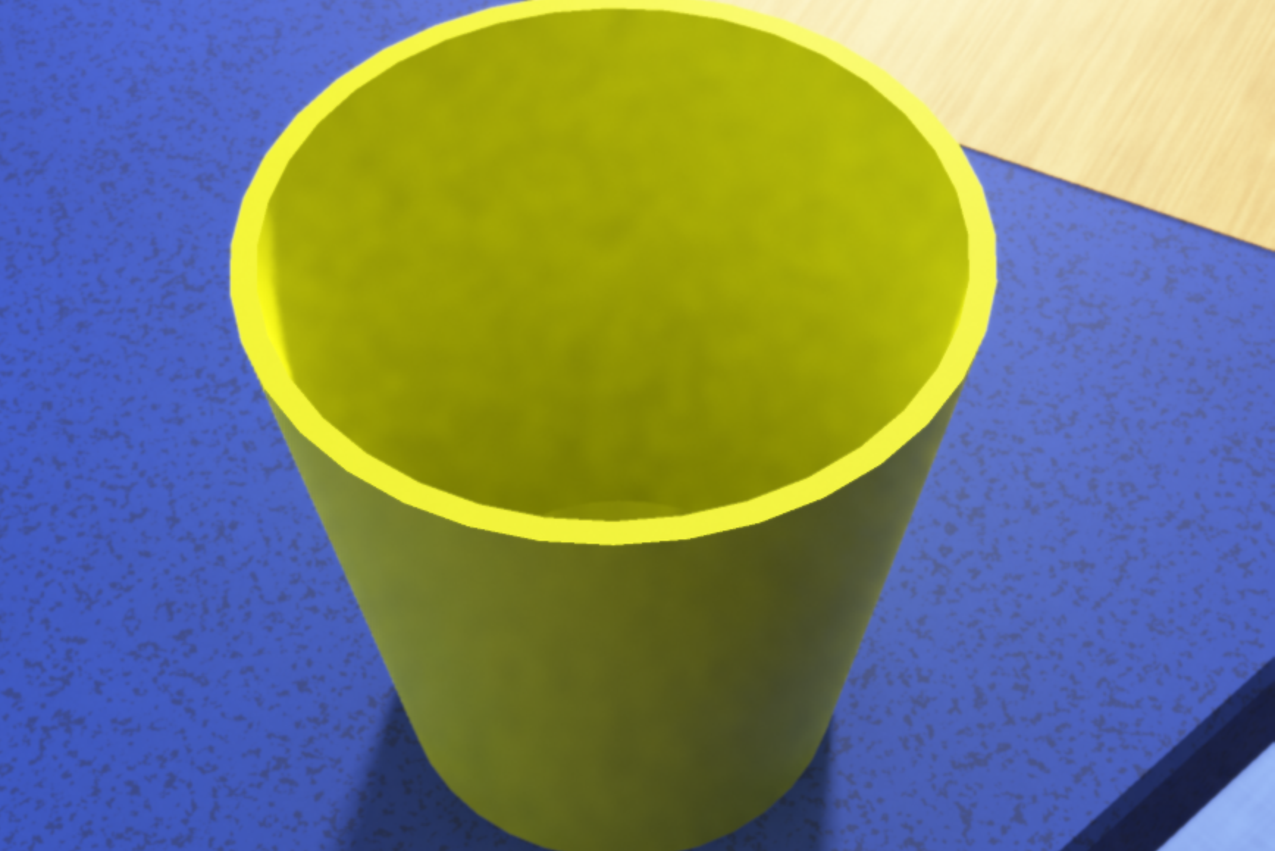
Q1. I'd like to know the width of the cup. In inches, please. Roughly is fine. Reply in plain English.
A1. My estimate is 3 inches.

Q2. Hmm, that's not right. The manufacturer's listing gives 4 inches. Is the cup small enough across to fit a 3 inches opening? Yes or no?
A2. No

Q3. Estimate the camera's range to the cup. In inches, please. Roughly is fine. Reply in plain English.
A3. 16 inches from the camera.

